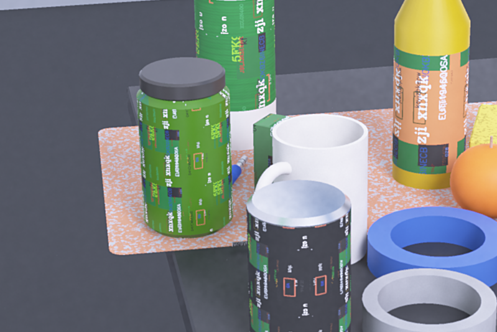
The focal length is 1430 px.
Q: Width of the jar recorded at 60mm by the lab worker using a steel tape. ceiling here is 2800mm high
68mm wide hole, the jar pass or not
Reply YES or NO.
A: YES
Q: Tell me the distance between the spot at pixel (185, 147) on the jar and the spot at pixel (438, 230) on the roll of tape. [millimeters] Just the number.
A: 176
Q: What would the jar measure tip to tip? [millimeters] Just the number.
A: 121
